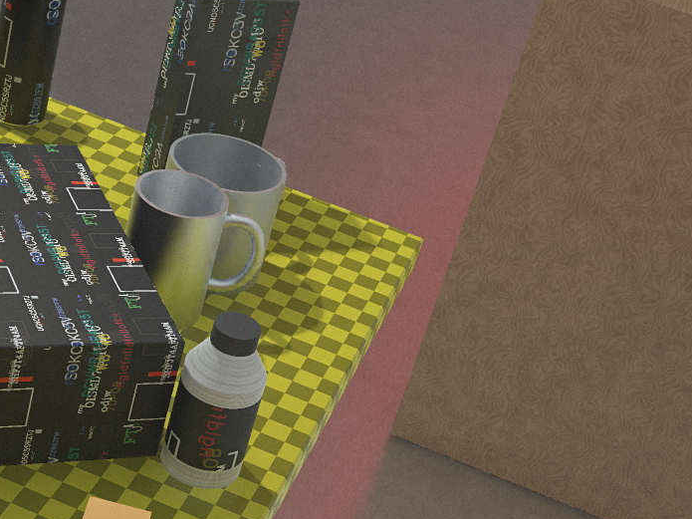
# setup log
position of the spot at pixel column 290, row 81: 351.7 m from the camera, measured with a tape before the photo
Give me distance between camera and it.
It looks closer to 351.7 cm, so I'd double-check that 351.7 m.
